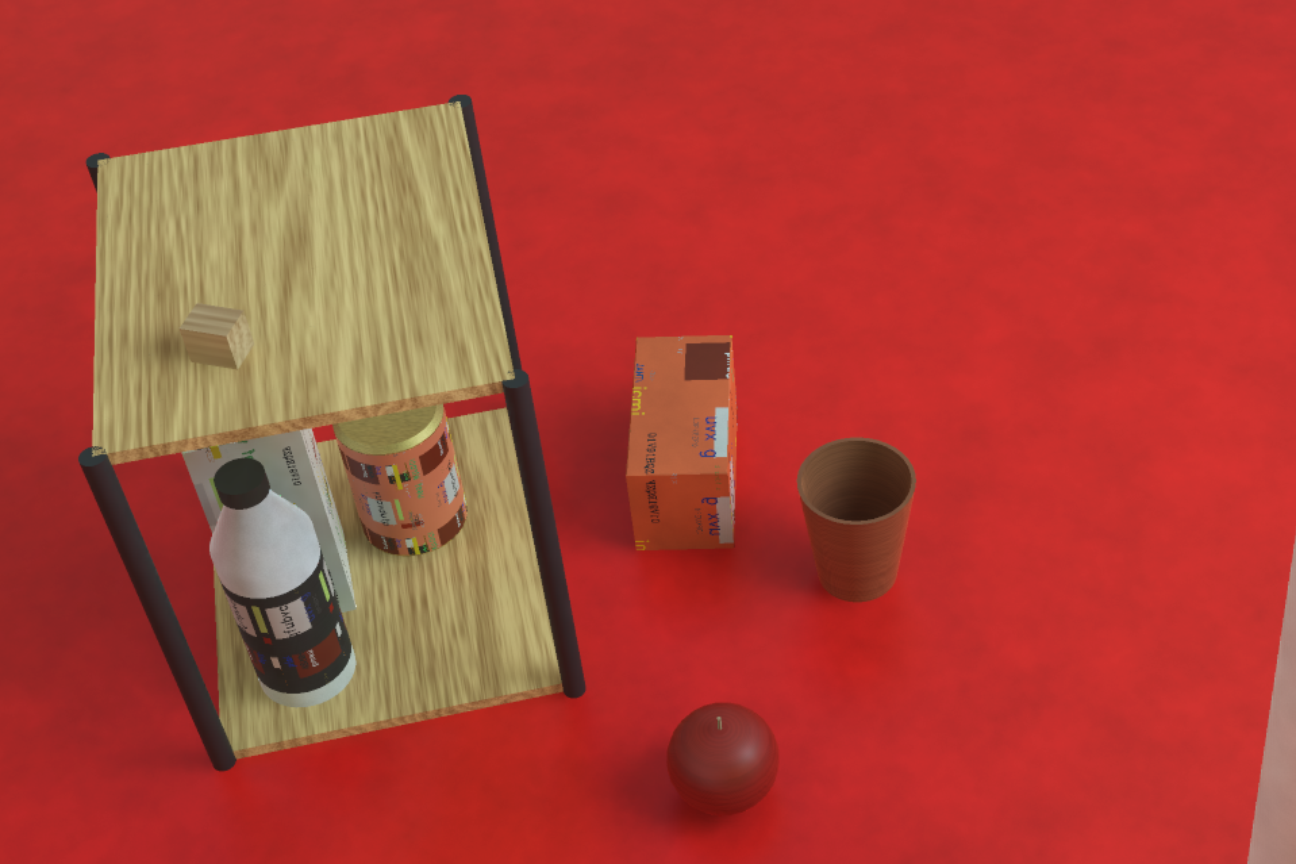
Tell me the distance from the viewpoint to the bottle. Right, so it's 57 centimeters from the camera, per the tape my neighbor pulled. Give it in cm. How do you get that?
Depth ≈ 57.0 cm (from the question)
No estimate is needed, so the answer is 57.0 cm.
